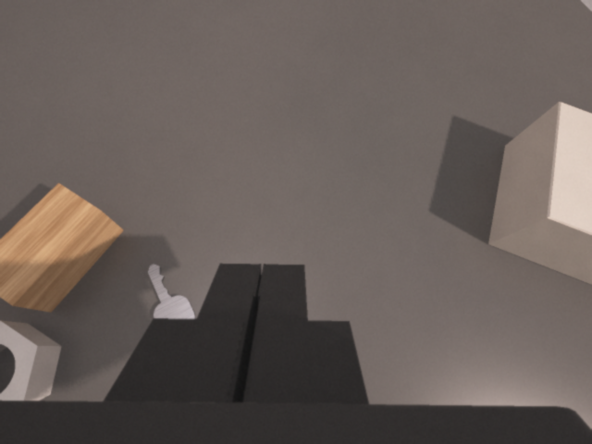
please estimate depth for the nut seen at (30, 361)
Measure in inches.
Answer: Depth: 6 in.
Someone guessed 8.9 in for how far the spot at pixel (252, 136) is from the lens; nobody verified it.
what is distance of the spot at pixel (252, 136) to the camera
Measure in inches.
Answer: It's roughly 9 in from the lens.
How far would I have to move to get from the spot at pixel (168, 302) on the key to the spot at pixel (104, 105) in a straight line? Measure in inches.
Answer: About 5.6 in.
